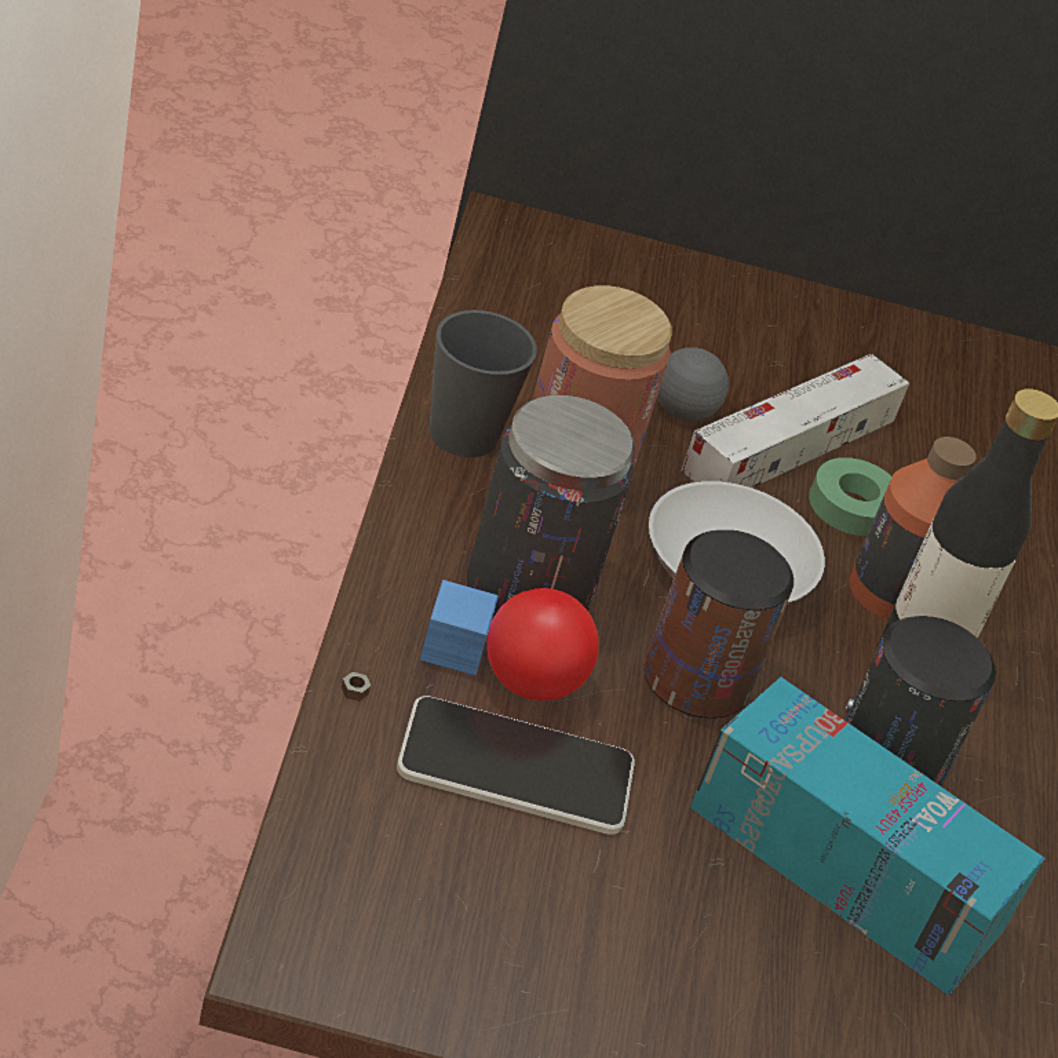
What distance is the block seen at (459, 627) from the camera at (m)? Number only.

1.45

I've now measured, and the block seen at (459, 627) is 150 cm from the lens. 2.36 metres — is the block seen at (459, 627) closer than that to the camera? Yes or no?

Yes

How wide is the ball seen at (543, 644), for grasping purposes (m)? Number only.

0.07

